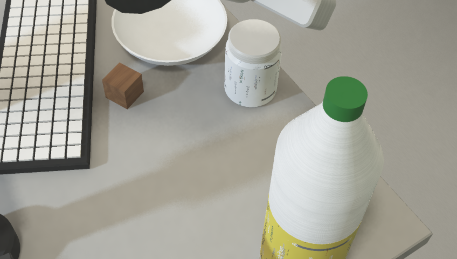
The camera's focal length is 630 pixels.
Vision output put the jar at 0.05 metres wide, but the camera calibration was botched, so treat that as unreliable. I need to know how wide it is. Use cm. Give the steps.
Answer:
Depth ~ 78.4 cm
Opposite edges: (225, 62), (280, 64)
Size in the image = sqrt((280 - 225)**2 + (64 - 62)**2) = 55 px
Physical size = depth * size in the image / focal length = 78.4 * 55 / 630 = 6.8 cm
